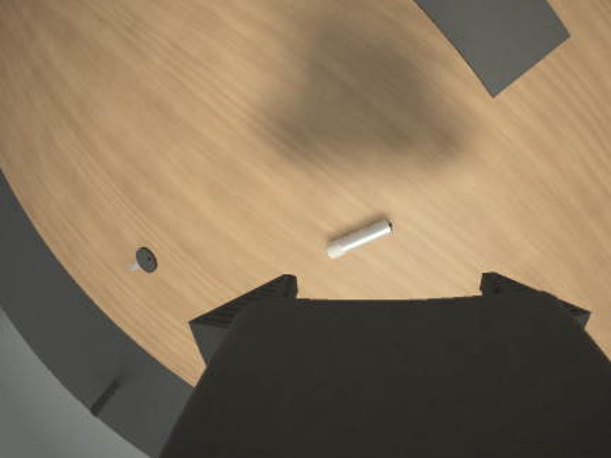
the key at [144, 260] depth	25 centimetres
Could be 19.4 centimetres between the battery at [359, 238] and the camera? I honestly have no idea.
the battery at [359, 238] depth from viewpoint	18.5 centimetres
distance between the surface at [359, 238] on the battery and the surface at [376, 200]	2.7 centimetres
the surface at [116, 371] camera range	184 centimetres
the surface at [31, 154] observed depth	26.3 centimetres
